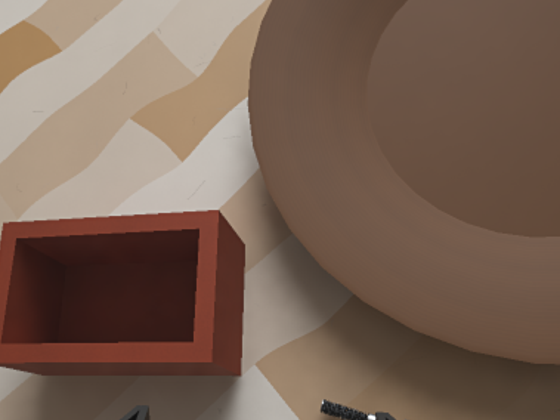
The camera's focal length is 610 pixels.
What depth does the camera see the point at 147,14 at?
Roughly 0.337 m

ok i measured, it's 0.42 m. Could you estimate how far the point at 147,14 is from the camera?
0.42 m

